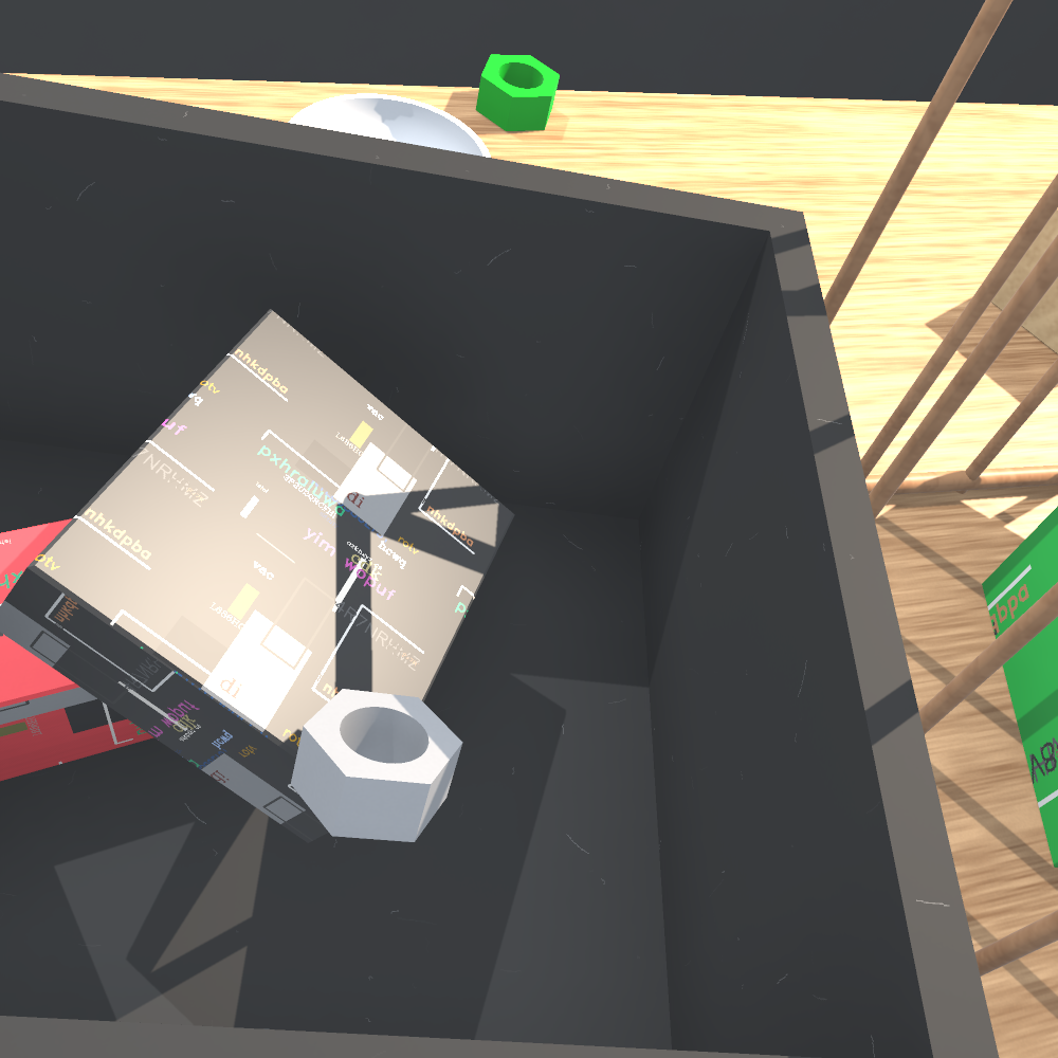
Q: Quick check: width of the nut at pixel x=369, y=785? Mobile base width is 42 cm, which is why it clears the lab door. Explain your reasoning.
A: Distance ≈ 19.1 cm
Opposite edges: (297, 750), (450, 782)
Size in pixels = sqrt((450 - 297)^2 + (782 - 750)^2) = 156 px
Focal length ≈ 1050 px
Actual size = distance * size in pixels / focal length = 19.1 * 156 / 1050 = 2.8 cm
